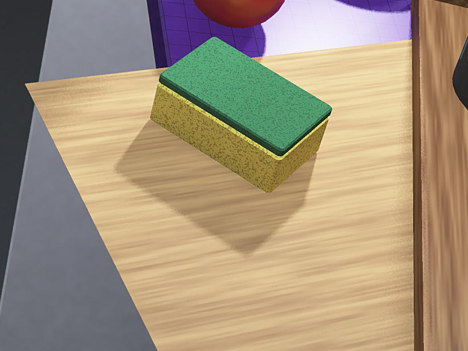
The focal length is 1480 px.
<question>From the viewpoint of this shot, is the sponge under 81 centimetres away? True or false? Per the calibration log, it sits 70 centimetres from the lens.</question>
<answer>true</answer>
